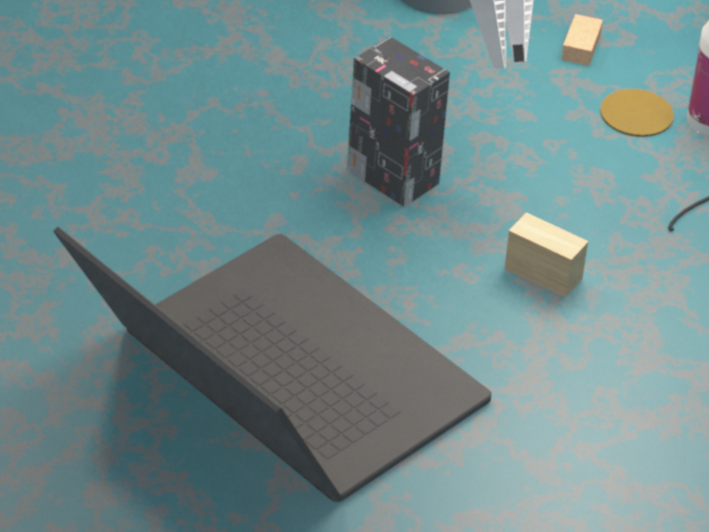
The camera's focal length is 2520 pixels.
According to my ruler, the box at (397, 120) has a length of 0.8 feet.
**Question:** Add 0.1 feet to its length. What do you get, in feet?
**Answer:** 0.9 feet

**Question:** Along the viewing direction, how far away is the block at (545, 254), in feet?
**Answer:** ~12.3 feet

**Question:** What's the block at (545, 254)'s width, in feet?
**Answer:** ~0.4 feet

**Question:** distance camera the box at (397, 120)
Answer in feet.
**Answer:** ~12.5 feet

